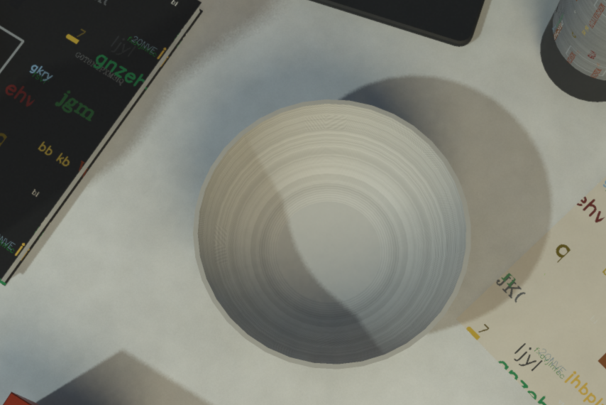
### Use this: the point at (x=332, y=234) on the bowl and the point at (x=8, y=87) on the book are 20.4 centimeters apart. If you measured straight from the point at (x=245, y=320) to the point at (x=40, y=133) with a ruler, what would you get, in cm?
Approx. 16.3 centimeters.

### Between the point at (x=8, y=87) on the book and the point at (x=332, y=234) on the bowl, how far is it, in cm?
20.4 centimeters.

